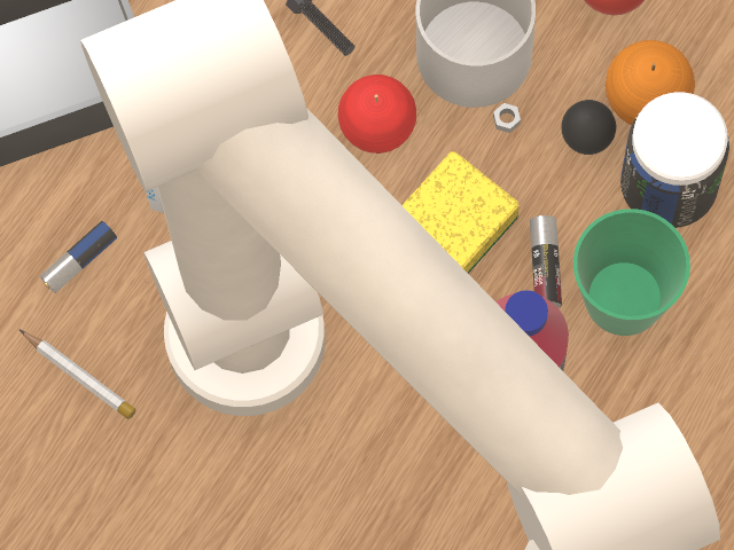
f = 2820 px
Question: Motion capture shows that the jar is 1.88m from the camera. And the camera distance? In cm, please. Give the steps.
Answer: Depth = 188.0 cm, as given
Answer: 188.0 cm
